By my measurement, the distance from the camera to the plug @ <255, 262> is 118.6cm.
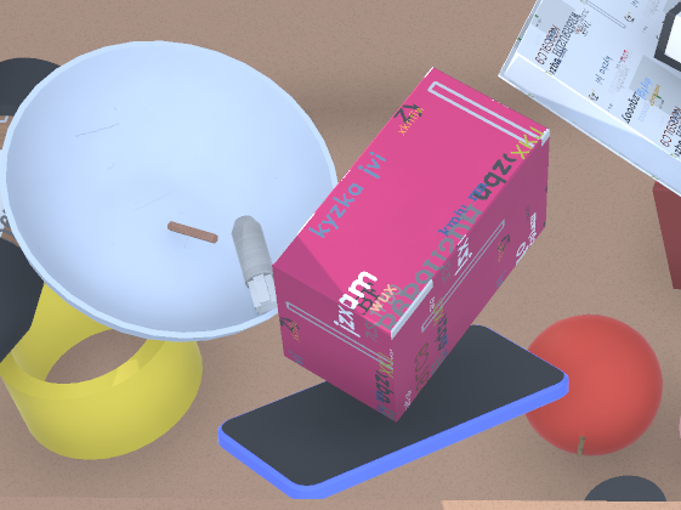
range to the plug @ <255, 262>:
118.6cm
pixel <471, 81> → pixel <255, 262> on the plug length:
22.5cm
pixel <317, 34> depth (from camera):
135.3cm
